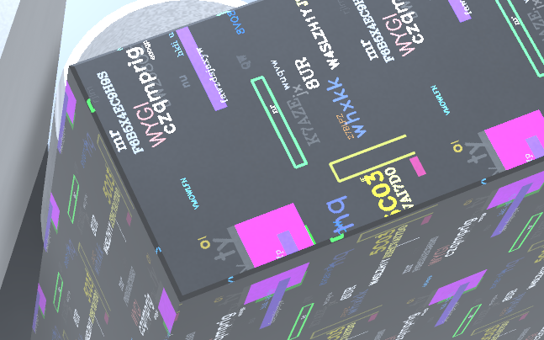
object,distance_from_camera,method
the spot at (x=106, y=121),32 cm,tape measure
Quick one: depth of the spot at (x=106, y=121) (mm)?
320 millimeters
